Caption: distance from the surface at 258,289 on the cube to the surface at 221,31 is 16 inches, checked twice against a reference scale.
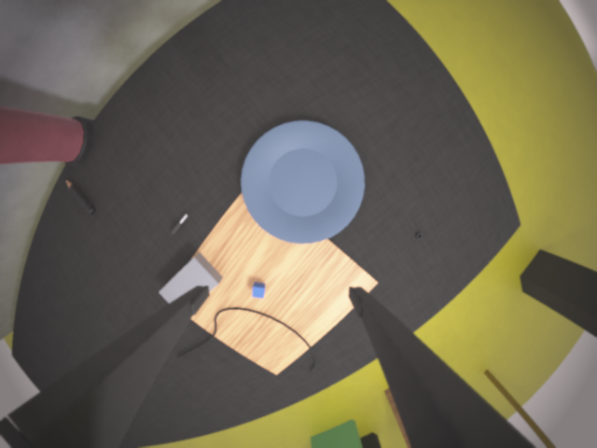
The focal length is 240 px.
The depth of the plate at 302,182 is 13 inches.
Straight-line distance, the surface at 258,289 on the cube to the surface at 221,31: 16 inches.
